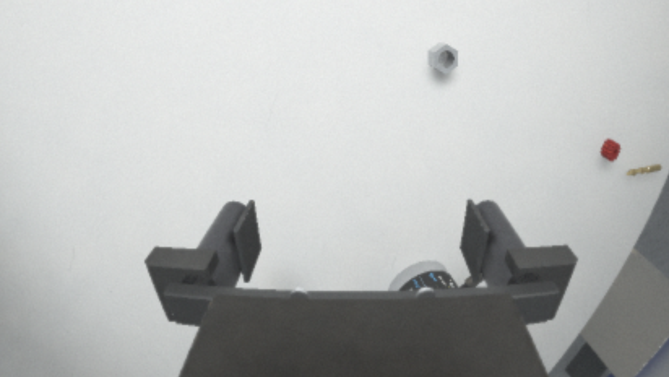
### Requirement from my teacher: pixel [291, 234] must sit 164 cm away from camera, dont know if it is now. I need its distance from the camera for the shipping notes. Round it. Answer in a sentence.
It's about 29 cm away.

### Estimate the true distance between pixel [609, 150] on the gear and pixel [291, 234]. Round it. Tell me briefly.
35 cm or so.

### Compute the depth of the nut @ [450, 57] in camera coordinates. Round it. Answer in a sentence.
The camera is 24 cm from the nut @ [450, 57].

